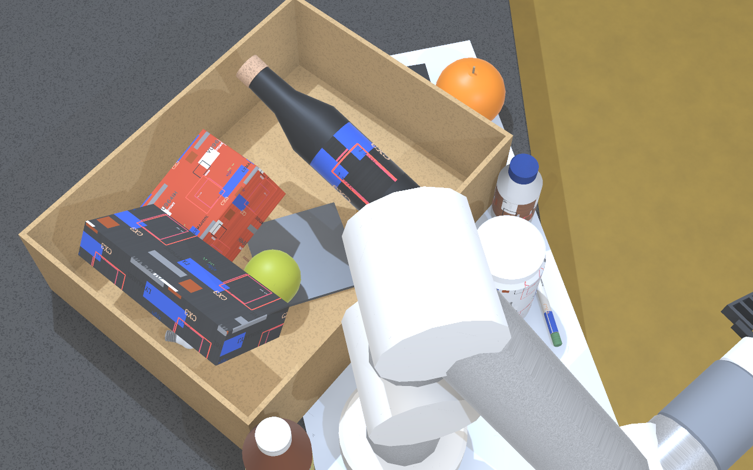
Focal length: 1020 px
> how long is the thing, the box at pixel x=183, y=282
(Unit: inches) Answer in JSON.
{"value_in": 7.8}
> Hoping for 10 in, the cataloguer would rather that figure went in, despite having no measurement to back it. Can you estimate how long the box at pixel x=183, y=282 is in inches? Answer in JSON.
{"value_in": 7.8}
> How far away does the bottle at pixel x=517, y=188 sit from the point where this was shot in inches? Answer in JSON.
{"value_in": 41.8}
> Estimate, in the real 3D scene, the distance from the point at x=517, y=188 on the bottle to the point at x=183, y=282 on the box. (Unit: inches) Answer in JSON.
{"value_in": 14.5}
